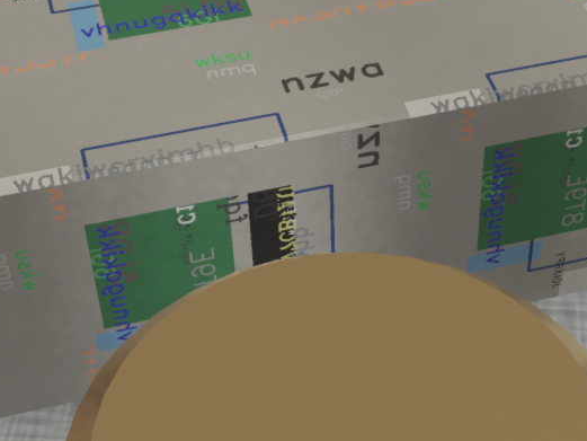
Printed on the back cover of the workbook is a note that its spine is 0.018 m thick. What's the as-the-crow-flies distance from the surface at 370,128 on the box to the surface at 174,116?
0.039 m
